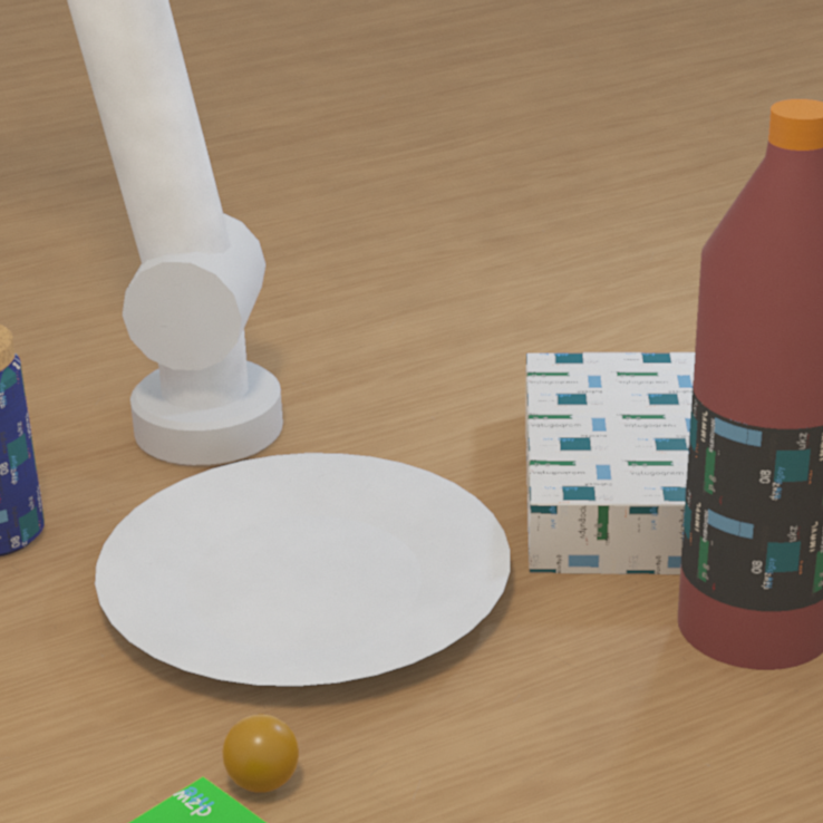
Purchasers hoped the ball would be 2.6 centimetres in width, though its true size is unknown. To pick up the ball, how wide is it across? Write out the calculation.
Distance: about 88.5 cm
Endpoints: (222, 753), (298, 753)
Size in the image = 298 - 222 = 76 px
Focal length: about 1730 px
Physical size = distance * size in the image / focal length = 88.5 * 76 / 1730 = 3.9 cm
